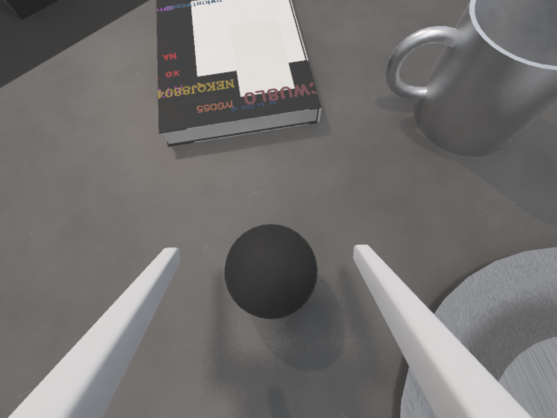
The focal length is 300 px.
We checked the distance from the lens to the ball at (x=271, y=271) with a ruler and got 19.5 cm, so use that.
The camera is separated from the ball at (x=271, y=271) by 19.5 cm.
